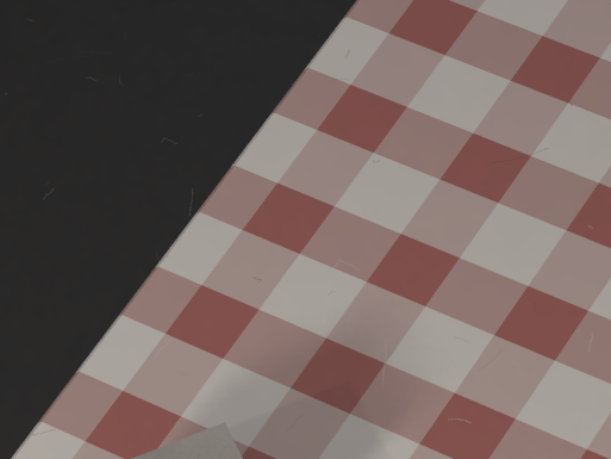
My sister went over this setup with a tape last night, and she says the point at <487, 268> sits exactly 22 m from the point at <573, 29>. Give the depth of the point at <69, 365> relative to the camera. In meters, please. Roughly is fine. Around 2.5 m
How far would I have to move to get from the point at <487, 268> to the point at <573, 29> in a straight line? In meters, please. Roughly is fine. About 0.1 m, going by the photo. Is 22 m a typo?
